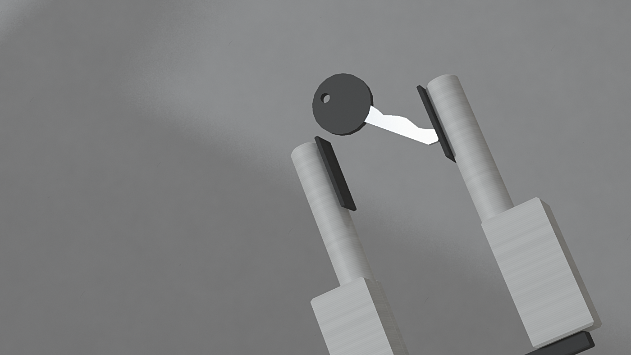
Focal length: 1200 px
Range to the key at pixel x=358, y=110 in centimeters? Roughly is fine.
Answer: Roughly 48 centimeters from the viewpoint.
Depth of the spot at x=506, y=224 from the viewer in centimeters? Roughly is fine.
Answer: Depth: 44 centimeters.
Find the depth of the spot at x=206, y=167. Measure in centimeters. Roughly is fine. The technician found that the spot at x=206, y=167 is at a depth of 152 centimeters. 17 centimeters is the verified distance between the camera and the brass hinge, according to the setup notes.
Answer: According to the information above, 152 centimeters.
